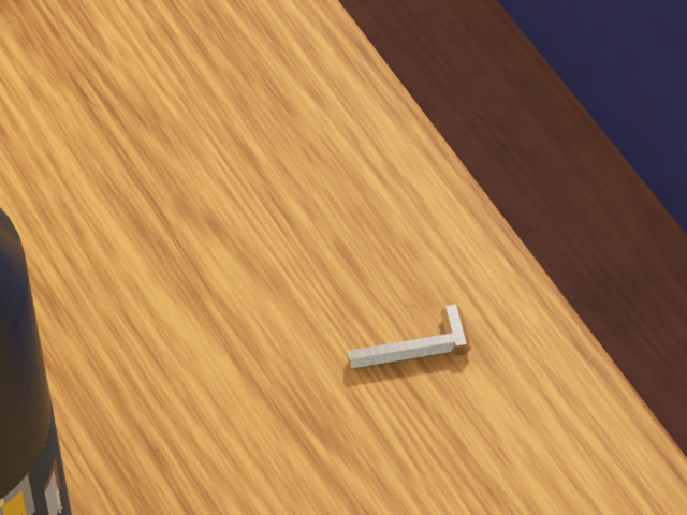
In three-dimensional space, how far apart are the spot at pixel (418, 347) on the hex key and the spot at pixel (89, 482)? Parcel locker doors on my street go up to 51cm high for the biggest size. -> 14.1cm
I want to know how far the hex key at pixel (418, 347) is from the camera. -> 113.3cm
